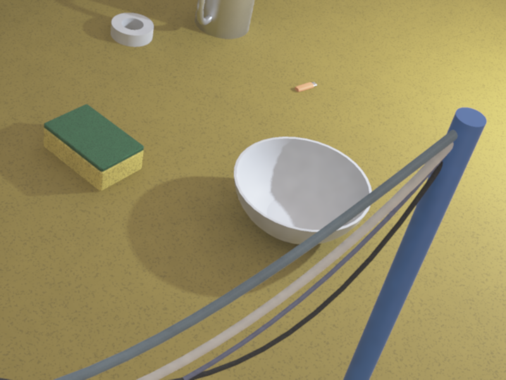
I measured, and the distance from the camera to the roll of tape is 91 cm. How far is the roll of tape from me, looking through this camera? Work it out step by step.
Distance = 91.0 cm (your figure)
Answer: 91.0 cm
